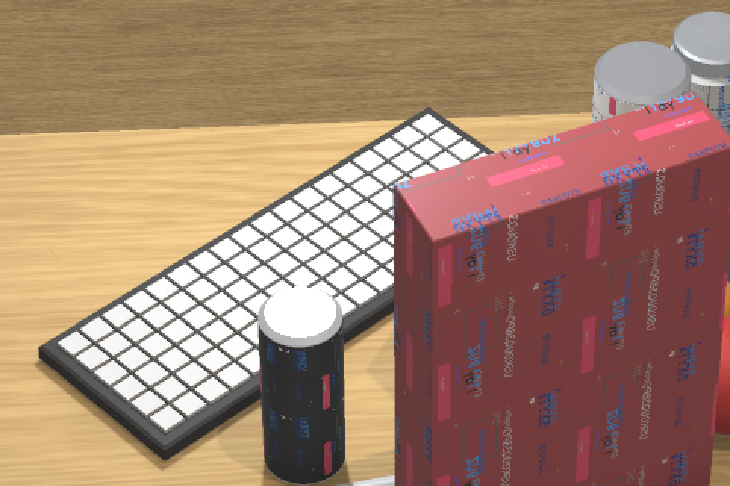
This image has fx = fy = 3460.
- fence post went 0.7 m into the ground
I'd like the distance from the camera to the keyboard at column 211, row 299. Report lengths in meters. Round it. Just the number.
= 2.3
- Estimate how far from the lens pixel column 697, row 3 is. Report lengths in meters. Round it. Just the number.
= 3.7
